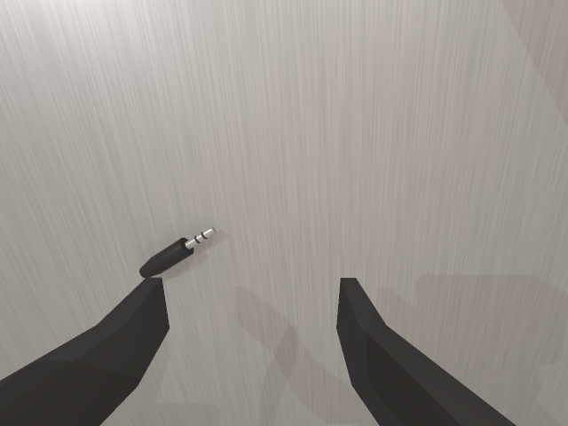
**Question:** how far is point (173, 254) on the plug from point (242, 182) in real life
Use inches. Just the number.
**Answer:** 1.6

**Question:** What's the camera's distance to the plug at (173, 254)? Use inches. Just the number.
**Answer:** 4.3

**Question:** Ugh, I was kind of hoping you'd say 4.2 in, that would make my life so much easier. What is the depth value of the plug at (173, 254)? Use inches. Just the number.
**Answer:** 4.3

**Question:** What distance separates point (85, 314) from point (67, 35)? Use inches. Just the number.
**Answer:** 4.6

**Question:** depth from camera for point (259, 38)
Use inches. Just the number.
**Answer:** 3.6

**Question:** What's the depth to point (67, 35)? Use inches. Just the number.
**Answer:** 3.5

